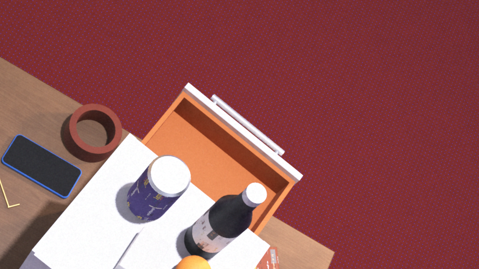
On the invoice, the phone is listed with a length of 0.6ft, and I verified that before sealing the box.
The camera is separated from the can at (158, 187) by 6.8ft.
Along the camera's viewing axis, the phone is 8.8ft out.
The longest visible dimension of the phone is 0.6ft.
